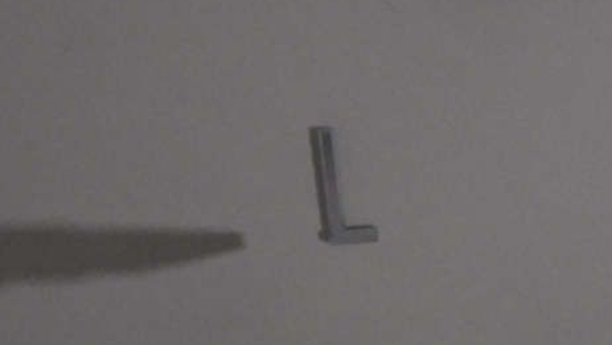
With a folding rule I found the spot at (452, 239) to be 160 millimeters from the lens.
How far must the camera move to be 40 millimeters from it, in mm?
120
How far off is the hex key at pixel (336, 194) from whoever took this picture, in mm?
151
